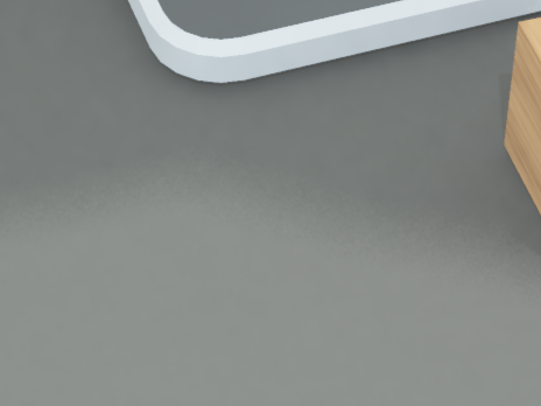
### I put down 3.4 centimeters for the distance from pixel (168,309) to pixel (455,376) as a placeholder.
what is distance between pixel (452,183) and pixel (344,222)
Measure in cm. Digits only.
1.7

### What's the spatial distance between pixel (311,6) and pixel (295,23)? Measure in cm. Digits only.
0.4

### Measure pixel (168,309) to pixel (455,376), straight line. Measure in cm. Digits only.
3.8

